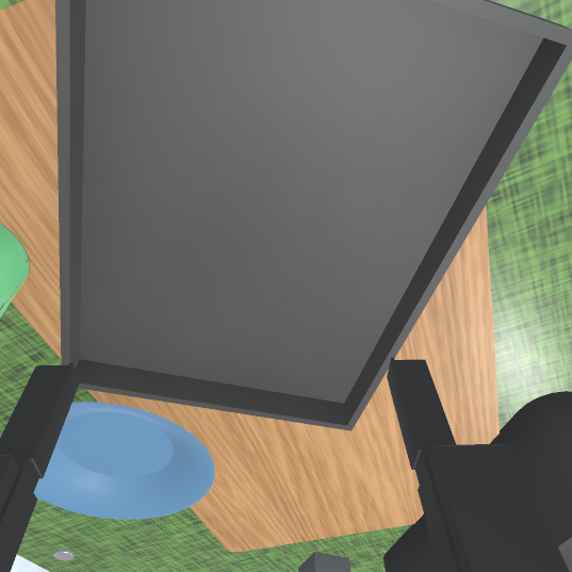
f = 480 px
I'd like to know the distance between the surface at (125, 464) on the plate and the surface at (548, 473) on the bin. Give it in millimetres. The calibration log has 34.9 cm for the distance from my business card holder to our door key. 297
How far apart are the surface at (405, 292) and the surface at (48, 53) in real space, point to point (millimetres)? 204
